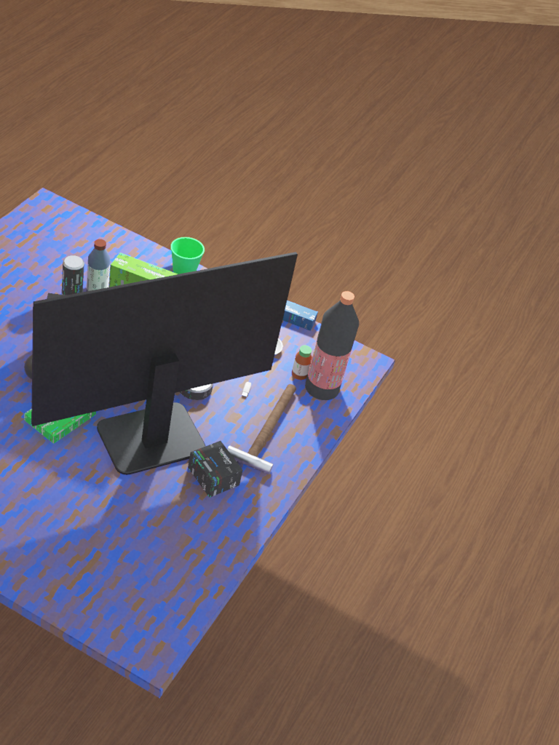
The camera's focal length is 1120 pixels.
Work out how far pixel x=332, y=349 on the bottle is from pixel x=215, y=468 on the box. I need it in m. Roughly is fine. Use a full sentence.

Taking depth into account, pixel x=332, y=349 on the bottle and pixel x=215, y=468 on the box are 0.4 metres apart.

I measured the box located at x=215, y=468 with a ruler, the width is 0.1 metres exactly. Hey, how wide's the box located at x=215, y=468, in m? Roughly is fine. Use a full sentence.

The width of the box located at x=215, y=468 is 0.1 metres.

